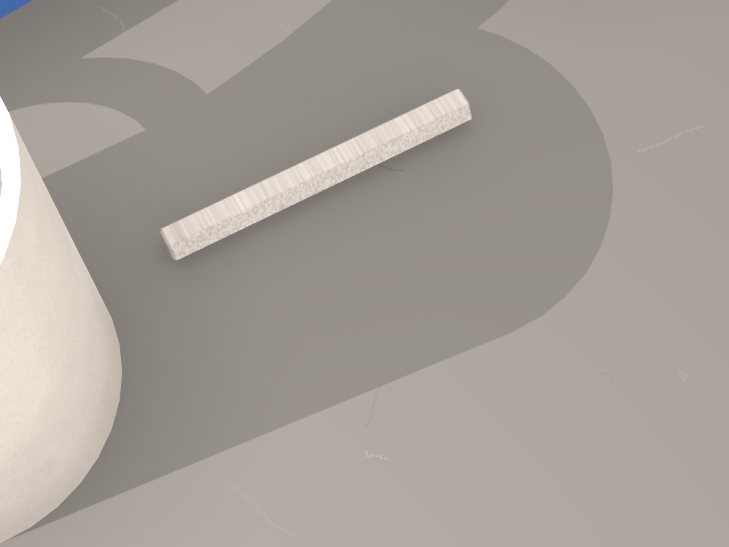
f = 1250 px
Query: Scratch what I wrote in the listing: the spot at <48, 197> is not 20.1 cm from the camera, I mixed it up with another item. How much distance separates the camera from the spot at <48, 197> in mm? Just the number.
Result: 225
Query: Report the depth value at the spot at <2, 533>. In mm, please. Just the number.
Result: 258
